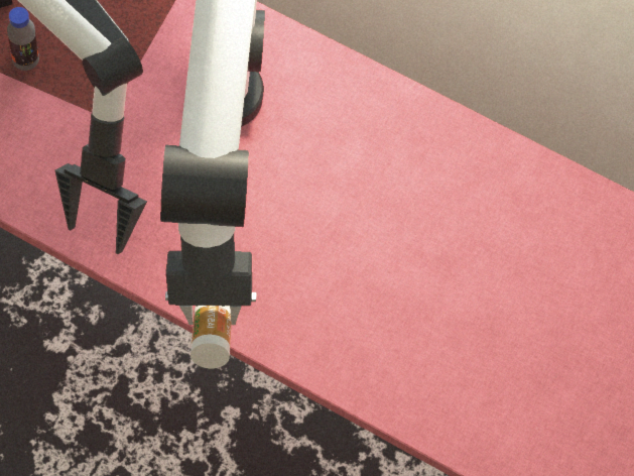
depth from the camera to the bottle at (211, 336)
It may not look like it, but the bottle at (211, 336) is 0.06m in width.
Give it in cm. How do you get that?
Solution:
Actual span = 6.0 cm (your figure)
Edge pixels: (192, 335), (230, 337)
Span in pixels = √((230 − 192)² + (337 − 335)²) = 38 px
Focal length ≈ 1510 px
Depth = focal length × actual span ÷ span in pixels = 1510 × 6.0 ÷ 38 = 238.4 cm
